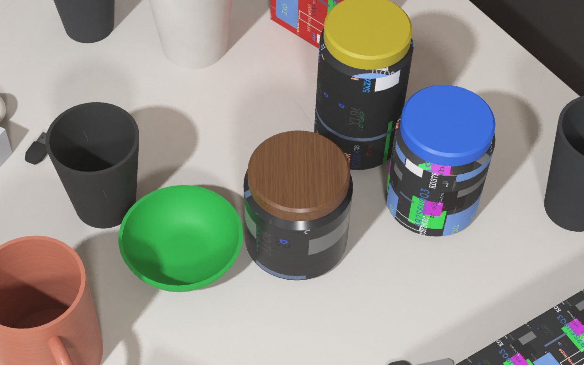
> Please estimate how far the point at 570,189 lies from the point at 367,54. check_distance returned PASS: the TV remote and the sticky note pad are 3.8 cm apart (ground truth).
approx. 19.1 cm
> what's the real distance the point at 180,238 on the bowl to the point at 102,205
approx. 6.9 cm
